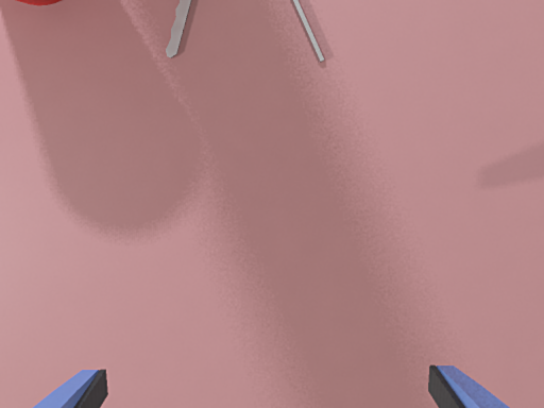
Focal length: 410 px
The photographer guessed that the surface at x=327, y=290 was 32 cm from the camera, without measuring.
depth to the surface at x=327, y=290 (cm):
25
